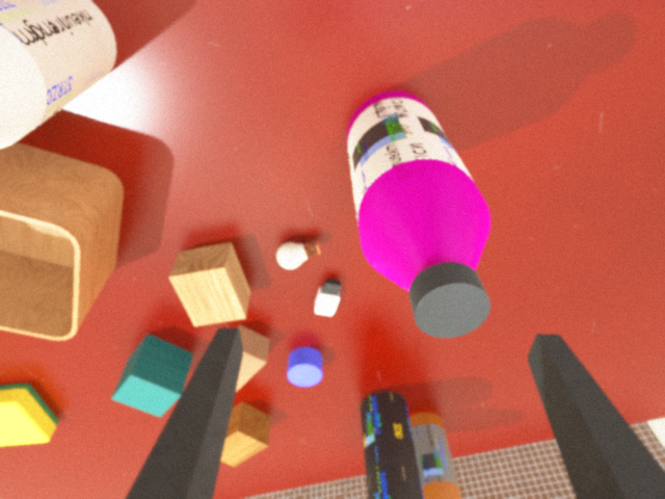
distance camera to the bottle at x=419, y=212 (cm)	19.4
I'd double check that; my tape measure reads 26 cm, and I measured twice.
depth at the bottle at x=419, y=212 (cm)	26
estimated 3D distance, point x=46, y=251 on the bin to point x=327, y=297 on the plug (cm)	32.2
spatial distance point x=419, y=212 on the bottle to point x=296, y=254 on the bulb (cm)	24.2
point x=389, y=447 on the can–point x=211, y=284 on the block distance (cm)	32.5
